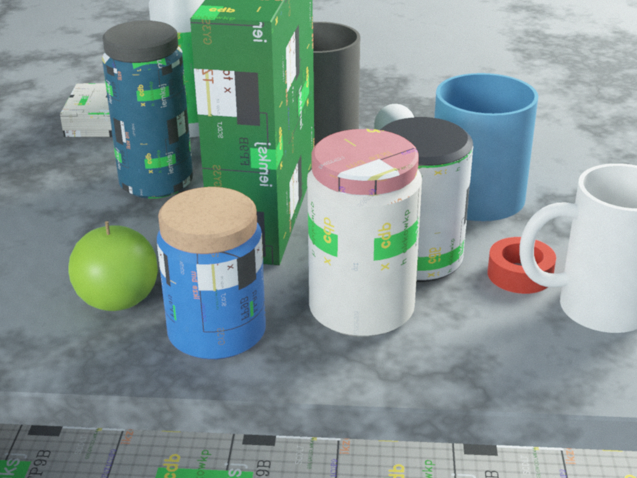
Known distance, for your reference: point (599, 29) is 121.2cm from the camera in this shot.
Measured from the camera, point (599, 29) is 121.2cm away.
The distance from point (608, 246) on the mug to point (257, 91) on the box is 26.9cm.
